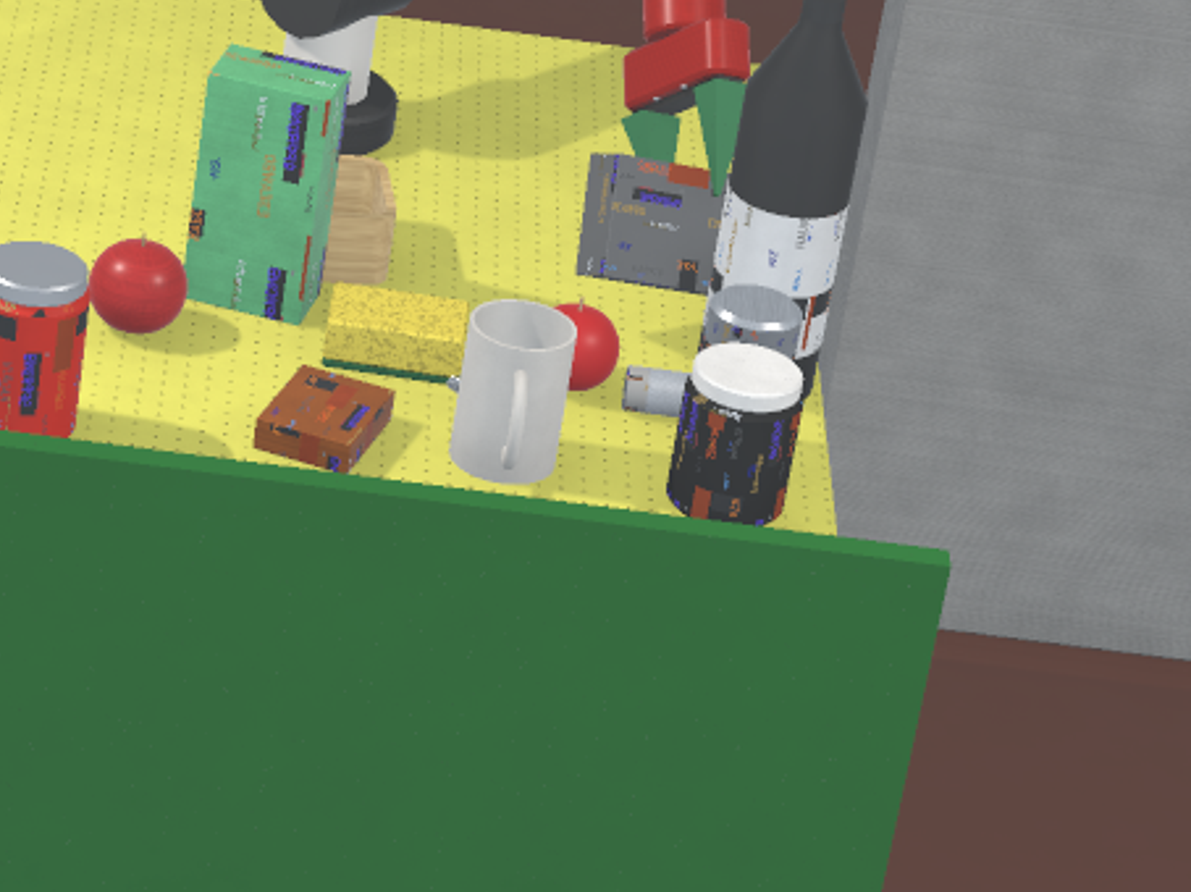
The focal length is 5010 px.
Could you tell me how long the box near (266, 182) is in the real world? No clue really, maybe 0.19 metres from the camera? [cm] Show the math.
Depth ≈ 364.0 cm
Opposite edges: (246, 309), (282, 55)
Span in pixels = √((282 - 246)² + (309 - 55)²) = 257 px
True span = depth × span in pixels / focal length = 364.0 × 257 / 5010 = 18.7 cm
